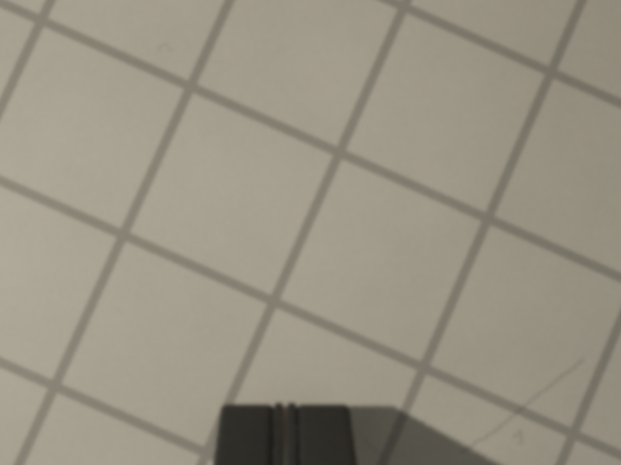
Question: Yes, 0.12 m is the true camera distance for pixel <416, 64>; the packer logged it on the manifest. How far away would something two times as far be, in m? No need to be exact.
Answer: 0.24 m

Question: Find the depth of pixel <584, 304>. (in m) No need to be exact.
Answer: approx. 0.12 m

